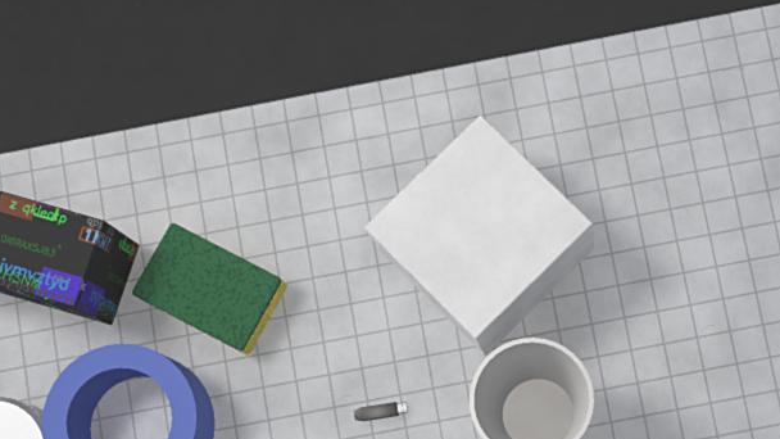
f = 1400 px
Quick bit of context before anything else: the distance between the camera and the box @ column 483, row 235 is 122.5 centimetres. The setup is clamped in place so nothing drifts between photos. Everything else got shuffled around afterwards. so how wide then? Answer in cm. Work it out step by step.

Depth = 122.5 cm, as given
Opposite edges: (422, 172), (545, 296)
Apparent size = √((545 - 422)² + (296 - 172)²) = 175 px
Real size = depth × apparent size / focal length = 122.5 × 175 / 1400 = 15.3 cm
